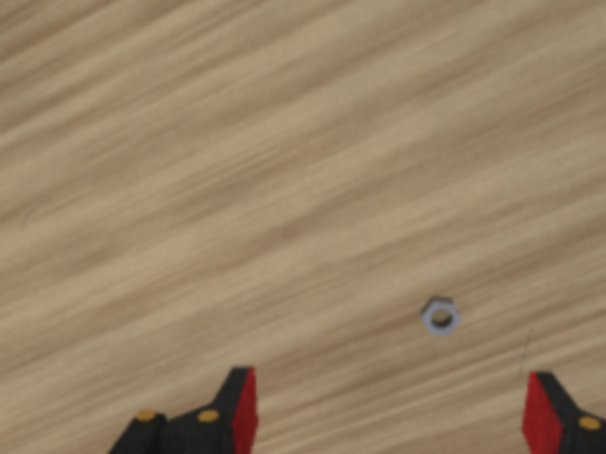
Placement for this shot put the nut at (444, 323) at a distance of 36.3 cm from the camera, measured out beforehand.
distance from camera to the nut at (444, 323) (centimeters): 36.3
